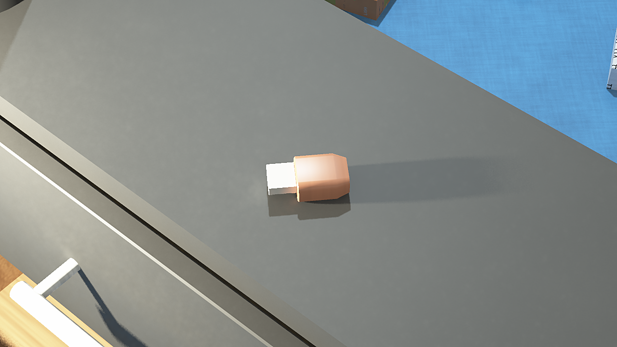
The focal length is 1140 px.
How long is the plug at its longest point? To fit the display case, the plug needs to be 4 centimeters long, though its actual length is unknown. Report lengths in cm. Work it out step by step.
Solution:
Depth ≈ 50.7 cm
Edges: (267, 181), (348, 174)
Span in pixels = √((348 - 267)² + (181 - 174)²) = 81 px
Physical span = depth × span in pixels / focal length = 50.7 × 81 / 1140 = 3.6 cm
